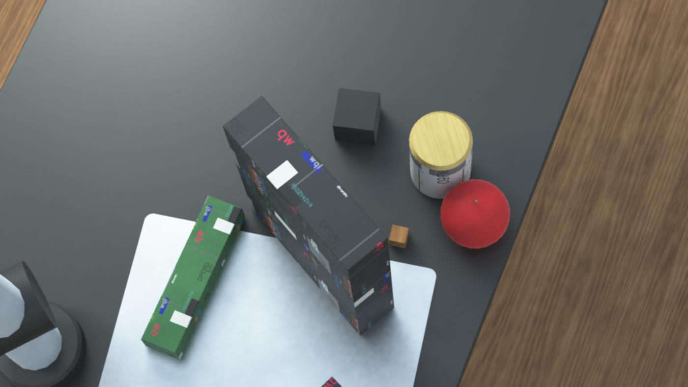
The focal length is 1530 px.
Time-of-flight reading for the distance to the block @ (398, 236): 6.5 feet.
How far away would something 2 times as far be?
13 feet

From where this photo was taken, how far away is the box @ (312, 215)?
5.6 feet

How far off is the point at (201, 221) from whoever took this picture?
6.5 feet

